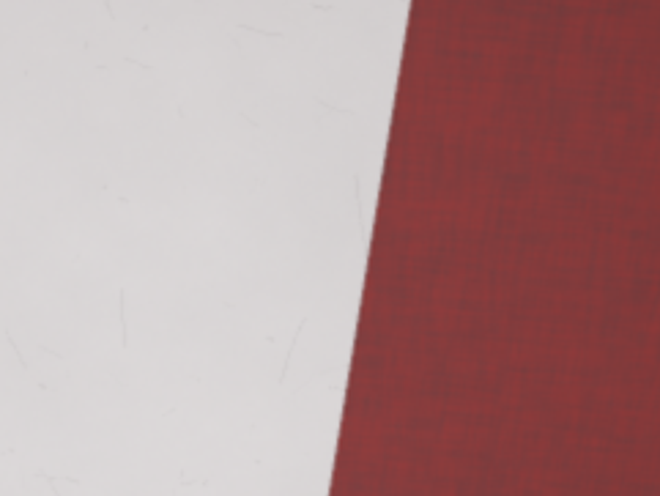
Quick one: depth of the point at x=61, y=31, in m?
0.322
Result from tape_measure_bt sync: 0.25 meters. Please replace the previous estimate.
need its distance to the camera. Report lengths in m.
0.25
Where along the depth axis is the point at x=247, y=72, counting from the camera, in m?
0.252
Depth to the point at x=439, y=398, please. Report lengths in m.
0.294
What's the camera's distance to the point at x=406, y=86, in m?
0.251
